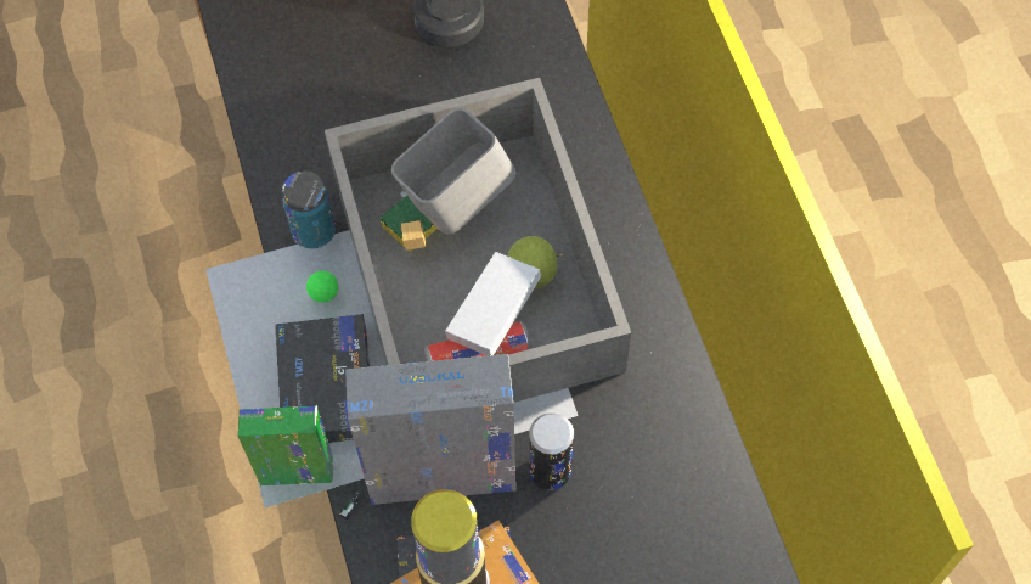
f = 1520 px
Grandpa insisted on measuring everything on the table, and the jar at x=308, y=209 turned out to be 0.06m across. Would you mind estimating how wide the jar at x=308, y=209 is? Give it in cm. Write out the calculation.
Physical size ≈ 6.0 cm, as given
No estimate is needed, so the answer is 6.0 cm.
